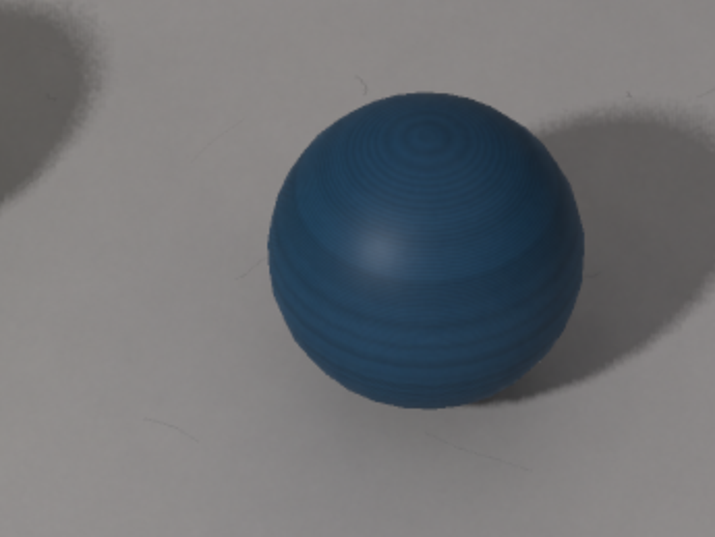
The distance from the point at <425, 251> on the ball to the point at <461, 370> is 0.023 m.
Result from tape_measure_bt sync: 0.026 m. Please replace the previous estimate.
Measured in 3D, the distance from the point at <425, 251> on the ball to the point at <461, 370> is 0.026 m.
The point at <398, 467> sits 0.454 m from the camera.
